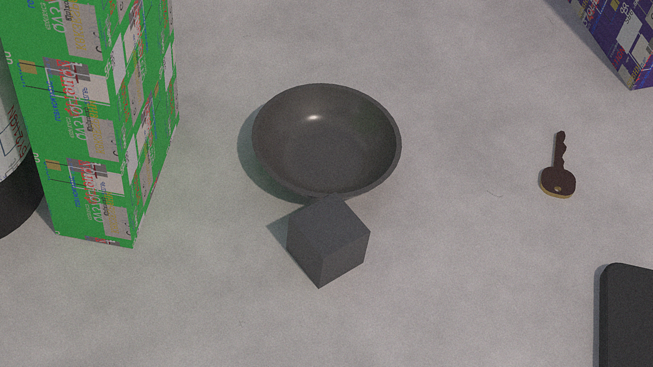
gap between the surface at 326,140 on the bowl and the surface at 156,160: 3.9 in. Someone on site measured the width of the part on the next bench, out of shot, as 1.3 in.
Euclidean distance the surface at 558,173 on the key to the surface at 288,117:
6.3 in
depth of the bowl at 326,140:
19.6 in
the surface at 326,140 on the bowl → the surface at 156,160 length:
3.9 in
